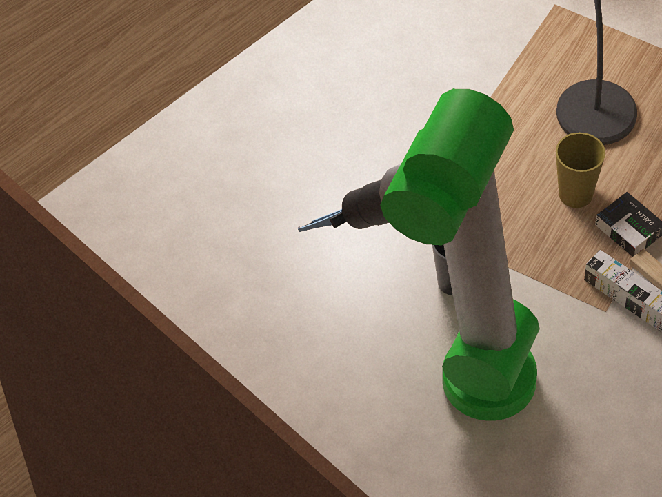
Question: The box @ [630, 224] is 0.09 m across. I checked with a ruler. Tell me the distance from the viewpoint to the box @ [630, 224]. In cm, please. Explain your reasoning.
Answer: Actual size = 9.0 cm (given)
Opposite edges: (609, 206), (651, 242)
Size in pixels = sqrt((651 - 609)^2 + (242 - 206)^2) = 55 px
Focal length: about 2050 px
Distance = focal length * actual size / size in pixels = 2050 * 9.0 / 55 = 335.5 cm
